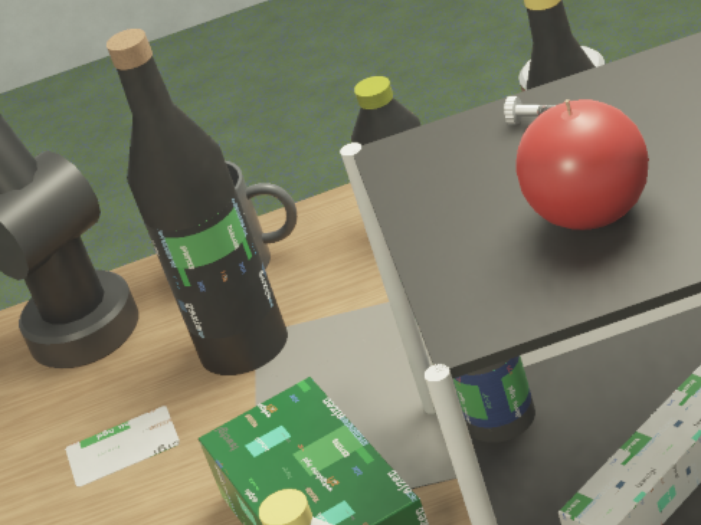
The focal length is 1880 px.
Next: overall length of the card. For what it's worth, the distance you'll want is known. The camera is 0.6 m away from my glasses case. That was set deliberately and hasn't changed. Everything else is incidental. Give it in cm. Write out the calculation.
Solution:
Distance from the camera ~ 148.9 cm
Opposite edges: (70, 467), (171, 425)
Size in the image = sqrt((171 - 70)**2 + (467 - 425)**2) = 109 px
Actual size = distance from the camera * size in the image / focal length = 148.9 * 109 / 1880 = 8.6 cm
